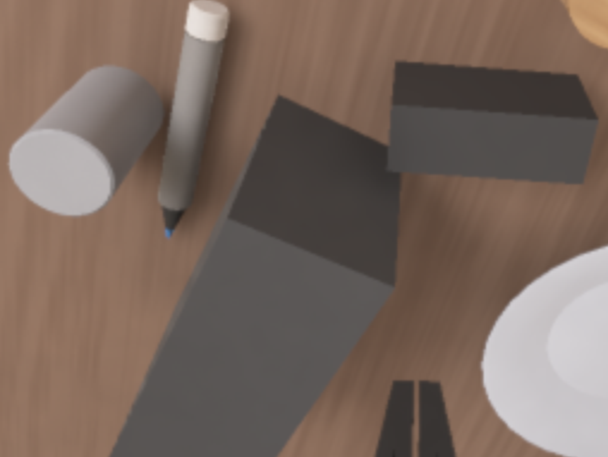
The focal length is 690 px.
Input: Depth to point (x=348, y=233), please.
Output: Roughly 8.9 inches.
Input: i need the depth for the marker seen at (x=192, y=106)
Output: About 10.5 inches.
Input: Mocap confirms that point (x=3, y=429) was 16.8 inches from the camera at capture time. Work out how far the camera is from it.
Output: That's 16.8 inches.
